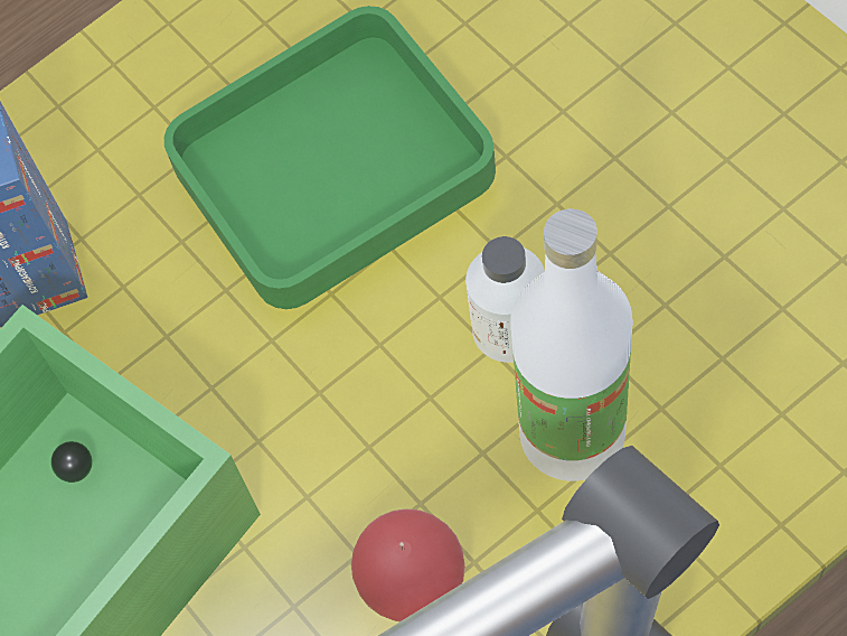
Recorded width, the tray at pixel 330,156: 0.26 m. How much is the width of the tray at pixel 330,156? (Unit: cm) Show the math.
Actual span ≈ 26.0 cm (your figure)
So the width is 26.0 cm.
